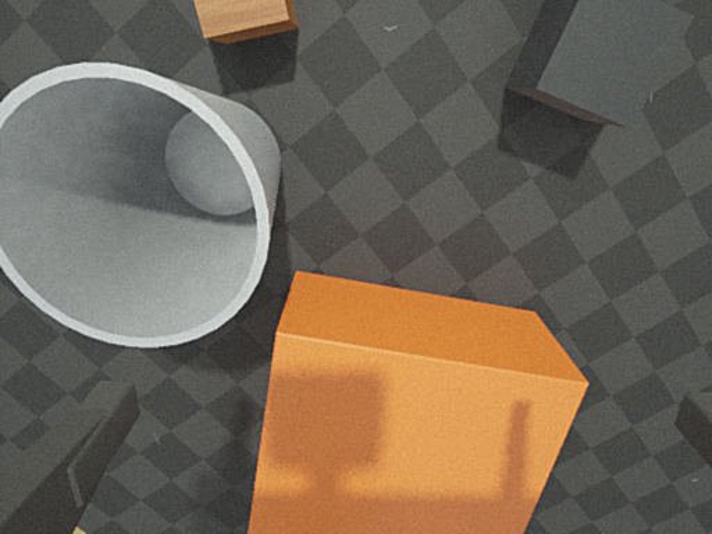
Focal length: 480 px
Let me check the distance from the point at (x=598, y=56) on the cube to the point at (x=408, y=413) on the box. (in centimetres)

roughly 14.5 cm

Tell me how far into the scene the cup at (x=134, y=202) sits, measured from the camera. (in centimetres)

18.3 cm, roughly.

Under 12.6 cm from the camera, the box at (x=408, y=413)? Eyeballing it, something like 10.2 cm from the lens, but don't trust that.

no

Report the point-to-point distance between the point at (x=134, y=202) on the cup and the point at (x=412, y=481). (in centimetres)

Straight line: 15.9 cm.

